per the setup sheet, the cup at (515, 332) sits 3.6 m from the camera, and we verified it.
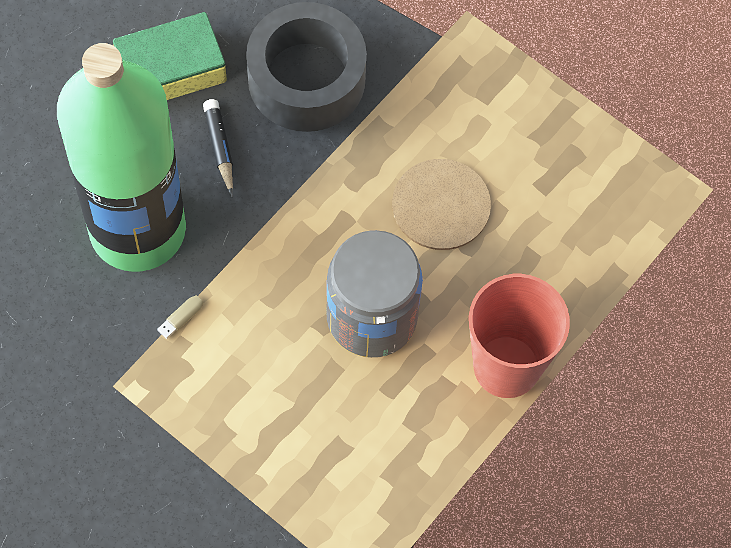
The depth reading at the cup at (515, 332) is 3.6 m.
